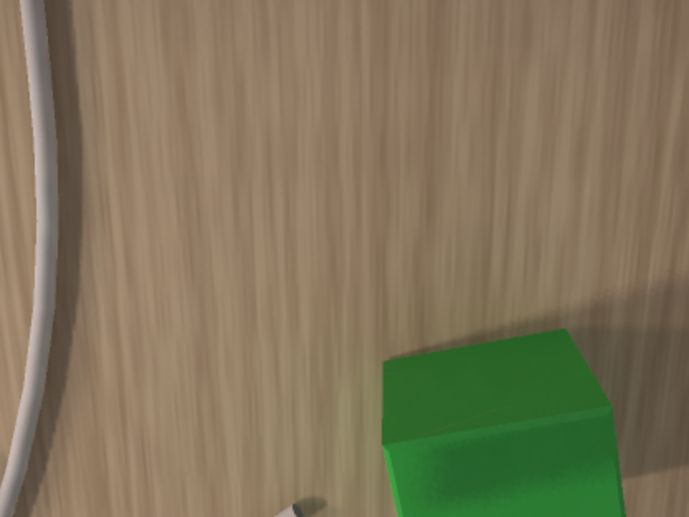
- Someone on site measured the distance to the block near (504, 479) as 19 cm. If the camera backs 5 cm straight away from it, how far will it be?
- 24 cm.
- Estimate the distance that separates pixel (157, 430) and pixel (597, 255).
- 13.9 cm.
